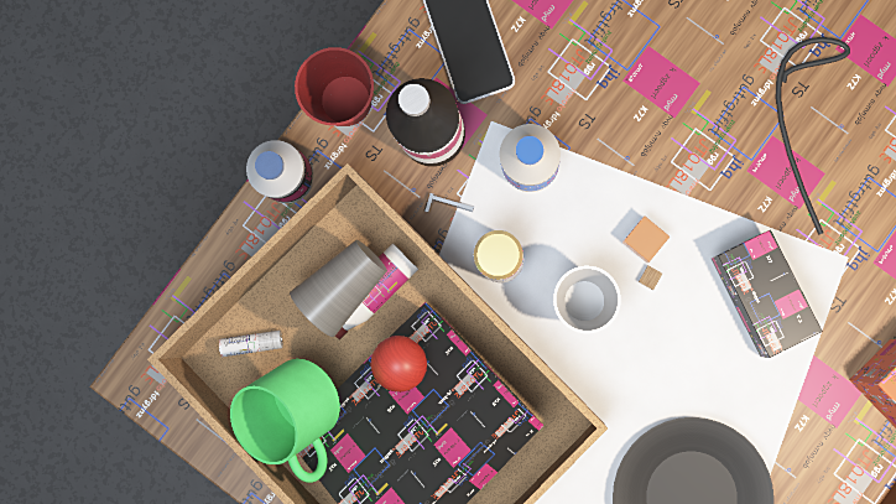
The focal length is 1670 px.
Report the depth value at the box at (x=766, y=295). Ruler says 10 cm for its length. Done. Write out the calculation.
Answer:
Actual span ≈ 10.0 cm (your figure)
Endpoints: (741, 244), (792, 346)
Span in the image = √((792 − 741)² + (346 − 244)²) = 114 px
Distance from the camera = focal length × actual span ÷ span in the image = 1670 × 10.0 ÷ 114 = 146.5 cm
